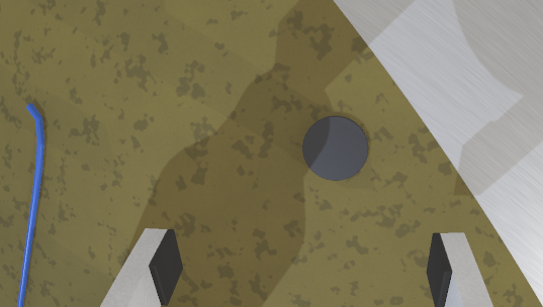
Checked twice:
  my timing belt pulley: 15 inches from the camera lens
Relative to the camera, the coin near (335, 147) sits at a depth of 5.7 inches.
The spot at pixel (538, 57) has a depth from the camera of 4.9 inches.
